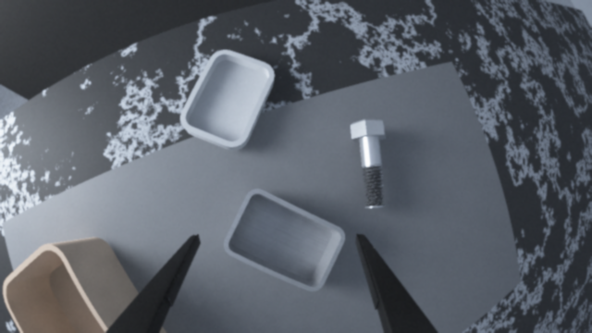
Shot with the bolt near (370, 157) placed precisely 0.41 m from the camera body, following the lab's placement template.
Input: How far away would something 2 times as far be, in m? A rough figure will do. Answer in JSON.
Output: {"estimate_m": 0.82}
